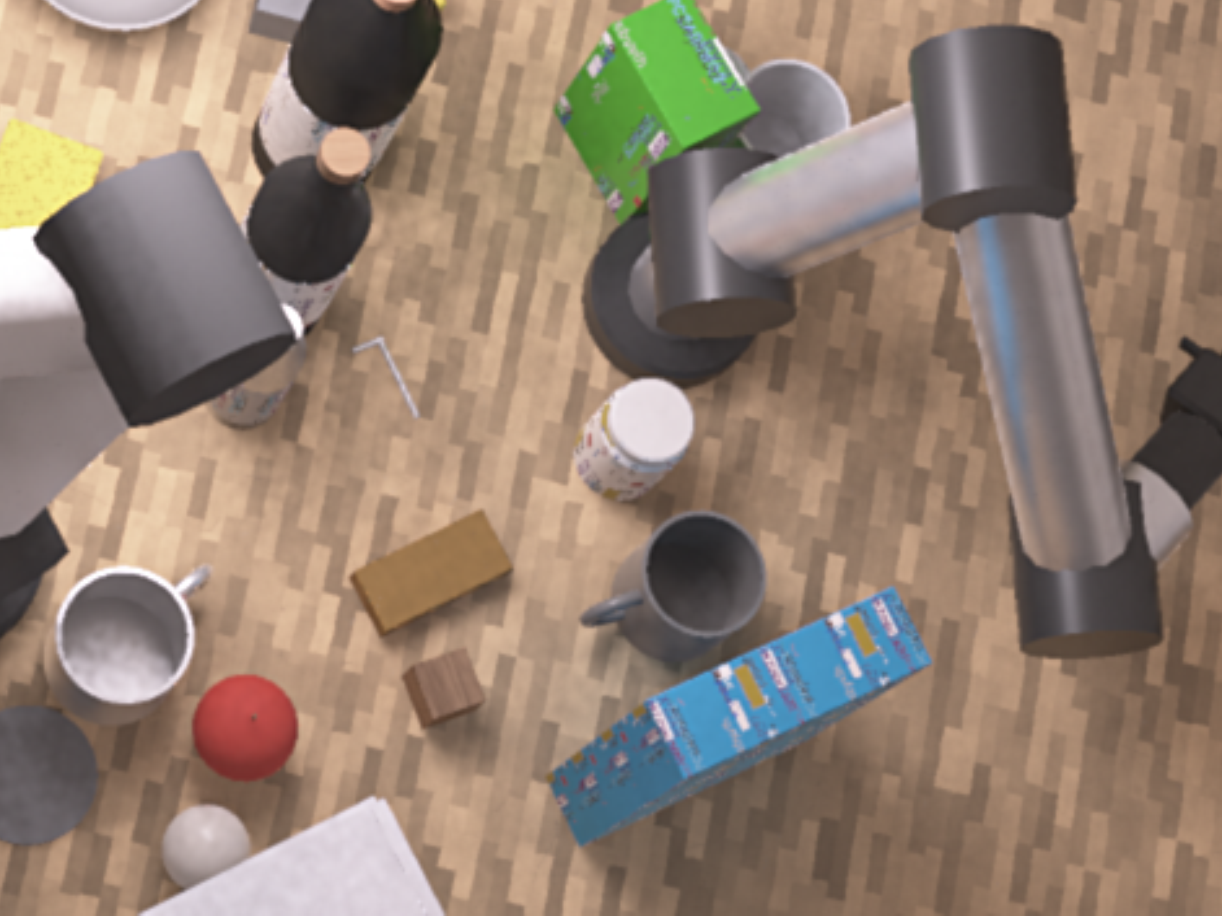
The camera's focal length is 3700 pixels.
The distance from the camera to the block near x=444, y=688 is 2.43 m.
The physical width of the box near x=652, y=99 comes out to 0.1 m.
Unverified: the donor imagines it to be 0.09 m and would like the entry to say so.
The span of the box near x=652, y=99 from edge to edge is 0.1 m.
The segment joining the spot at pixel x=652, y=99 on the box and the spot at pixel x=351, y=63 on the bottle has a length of 0.23 m.
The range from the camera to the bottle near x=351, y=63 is 2.32 m.
